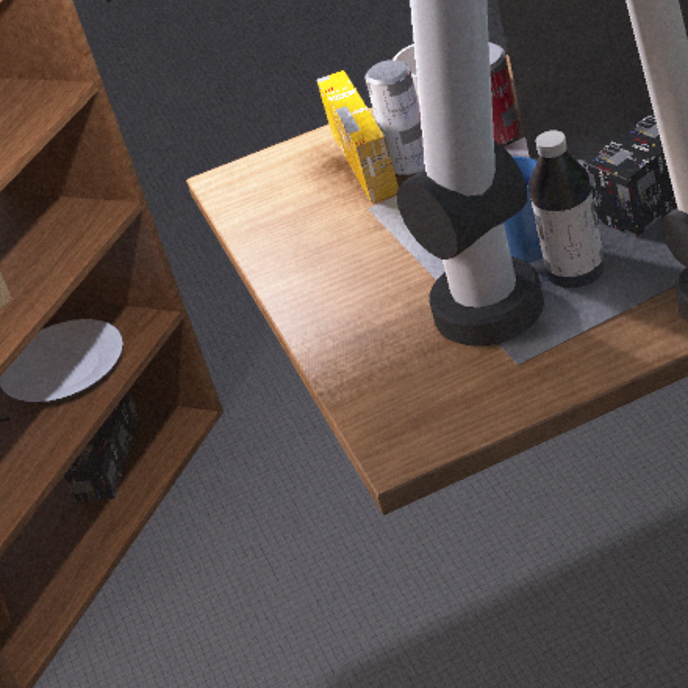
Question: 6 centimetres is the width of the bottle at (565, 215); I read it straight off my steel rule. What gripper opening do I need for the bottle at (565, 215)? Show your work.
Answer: Real size = 6.0 cm (as stated)
So the width is 6.0 cm.
